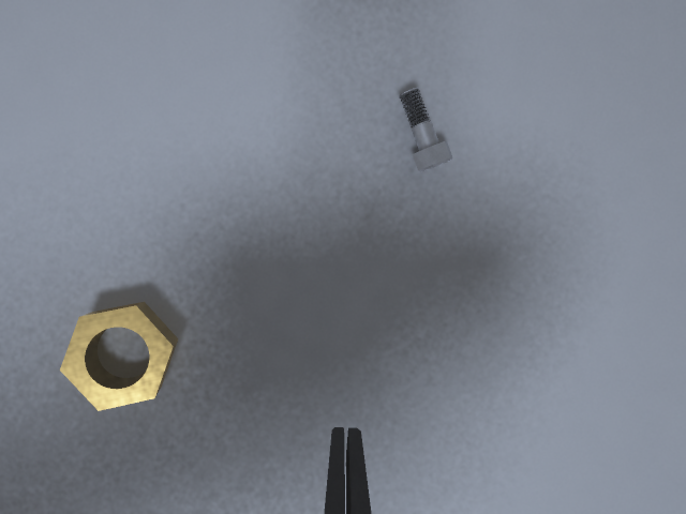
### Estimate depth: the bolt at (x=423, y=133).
0.251 metres

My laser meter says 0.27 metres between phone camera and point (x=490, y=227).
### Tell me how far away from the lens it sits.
0.27 metres

